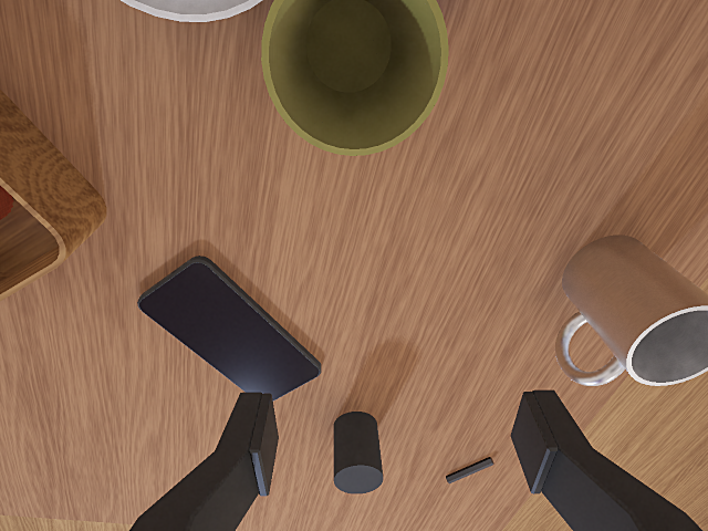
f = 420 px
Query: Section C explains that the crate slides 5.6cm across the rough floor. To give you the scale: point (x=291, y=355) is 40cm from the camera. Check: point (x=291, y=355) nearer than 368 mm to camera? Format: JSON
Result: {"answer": false}
